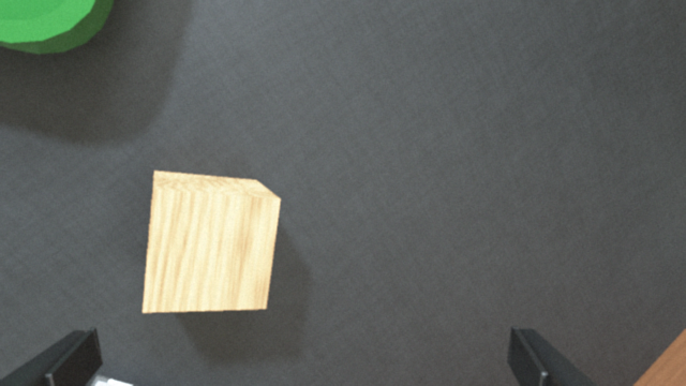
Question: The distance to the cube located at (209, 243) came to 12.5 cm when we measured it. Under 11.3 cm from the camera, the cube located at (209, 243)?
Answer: no

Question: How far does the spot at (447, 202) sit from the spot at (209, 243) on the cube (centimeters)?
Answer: 11.5 cm

